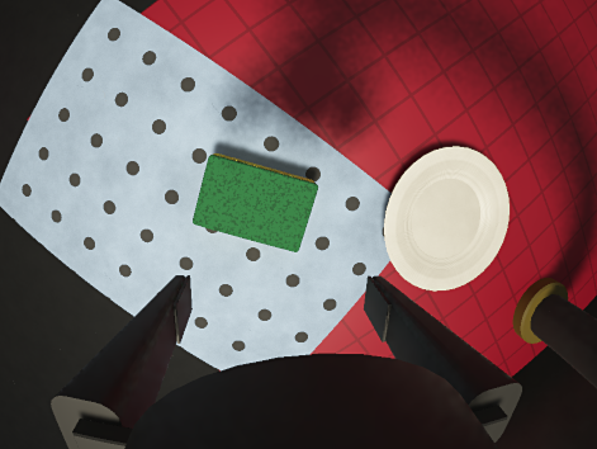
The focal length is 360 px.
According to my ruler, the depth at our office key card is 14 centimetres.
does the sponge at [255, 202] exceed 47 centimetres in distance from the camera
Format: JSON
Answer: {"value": false}
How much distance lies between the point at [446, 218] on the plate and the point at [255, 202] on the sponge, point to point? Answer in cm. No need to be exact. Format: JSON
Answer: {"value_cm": 20}
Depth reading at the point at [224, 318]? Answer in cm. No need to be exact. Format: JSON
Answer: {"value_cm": 37}
